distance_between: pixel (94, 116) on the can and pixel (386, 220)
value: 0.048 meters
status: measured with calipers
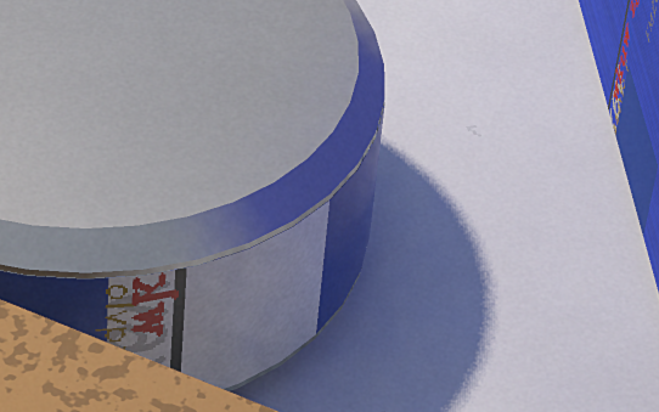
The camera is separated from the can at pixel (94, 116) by 0.295 meters.
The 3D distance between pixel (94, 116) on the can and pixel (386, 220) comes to 0.048 meters.
